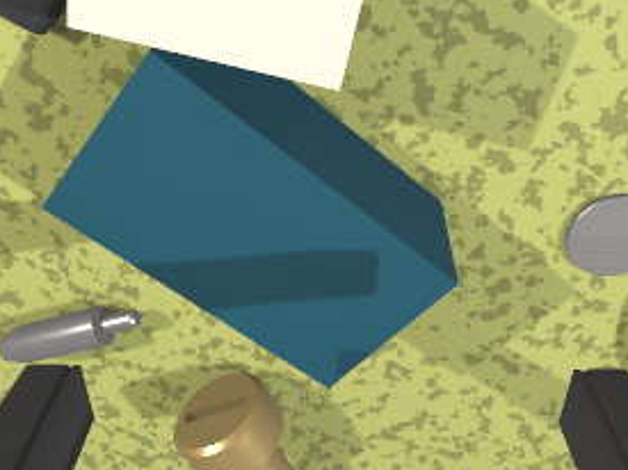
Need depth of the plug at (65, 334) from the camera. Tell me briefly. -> The distance from the camera to the plug at (65, 334) is 7.2 inches.
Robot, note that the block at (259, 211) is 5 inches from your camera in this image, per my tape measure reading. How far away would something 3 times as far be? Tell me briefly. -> It works out to 15 inches.
